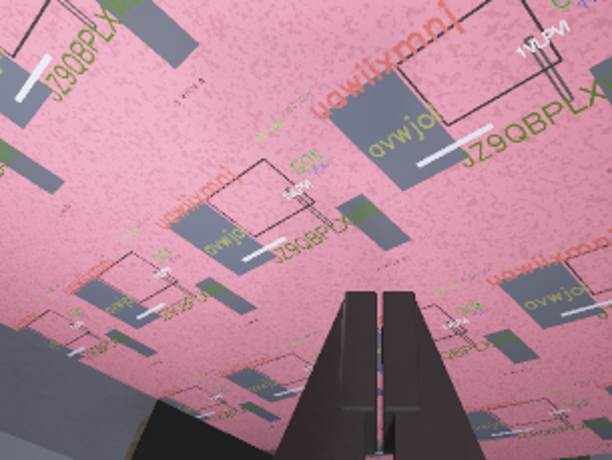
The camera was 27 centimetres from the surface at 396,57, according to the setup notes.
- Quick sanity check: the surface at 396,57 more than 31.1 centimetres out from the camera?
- nope
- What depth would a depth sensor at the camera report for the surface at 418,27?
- 25.6 centimetres
